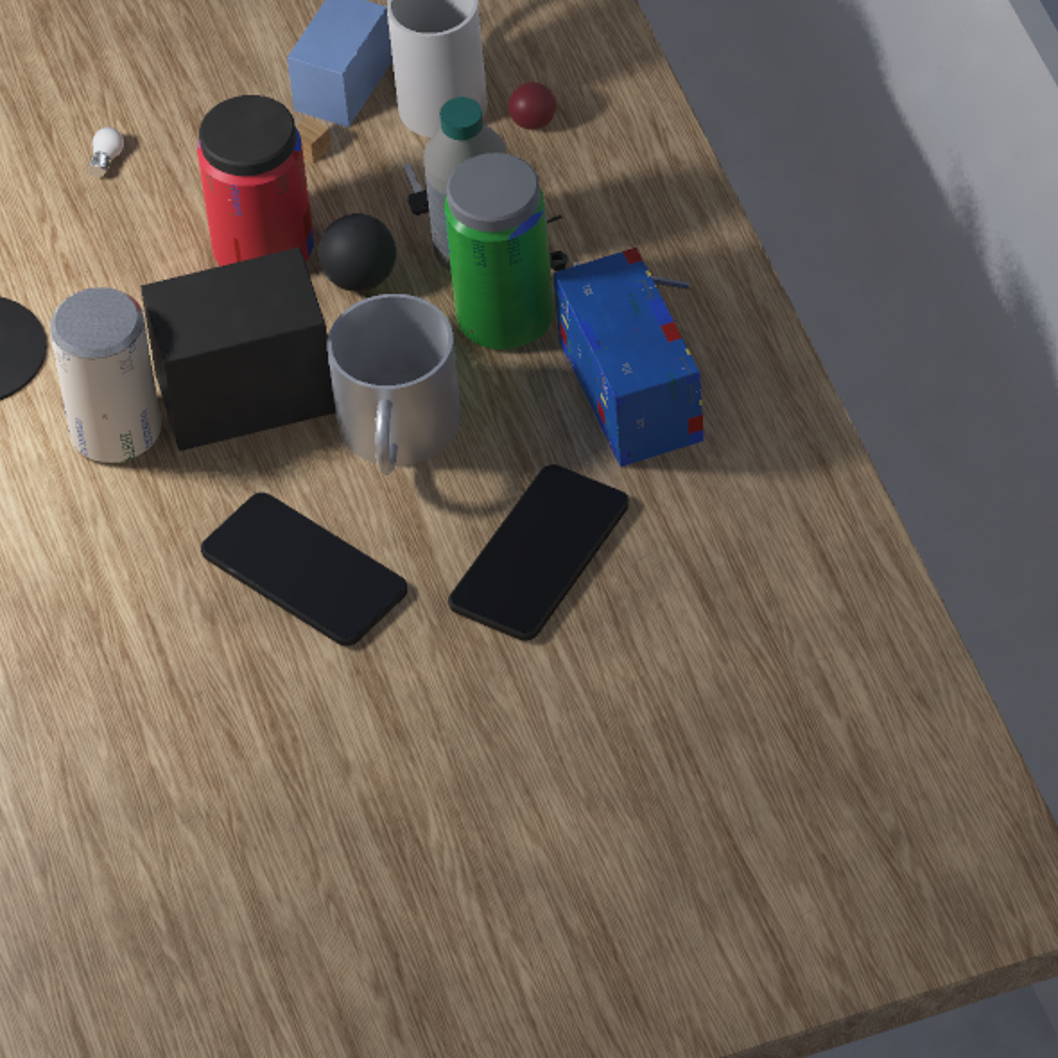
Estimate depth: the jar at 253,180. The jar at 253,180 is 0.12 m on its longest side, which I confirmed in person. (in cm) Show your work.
Actual size: about 12.0 cm (given)
Opposite edges: (242, 95), (263, 253)
Apparent size = sqrt((263 - 242)^2 + (253 - 95)^2) = 159 px
Focal length: about 5830 px
Depth = focal length * actual size / apparent size = 5830 * 12.0 / 159 = 440.0 cm
